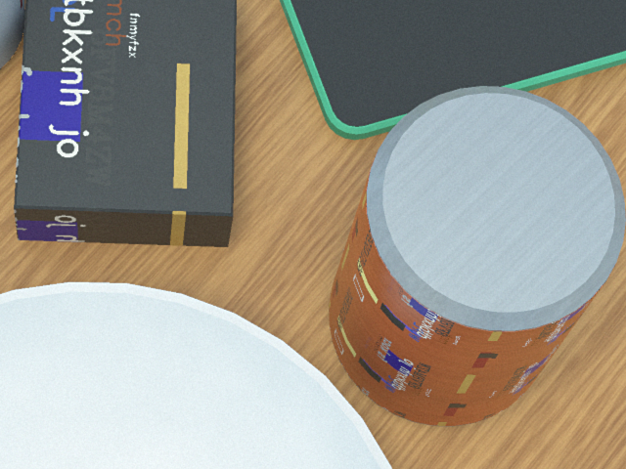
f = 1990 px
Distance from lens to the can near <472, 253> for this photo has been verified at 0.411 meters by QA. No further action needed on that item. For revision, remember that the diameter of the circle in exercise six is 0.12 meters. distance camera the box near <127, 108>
0.48 meters

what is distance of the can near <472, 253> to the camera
0.411 meters

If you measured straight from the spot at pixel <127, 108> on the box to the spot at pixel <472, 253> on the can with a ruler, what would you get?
0.109 meters

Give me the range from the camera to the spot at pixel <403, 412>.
0.476 meters

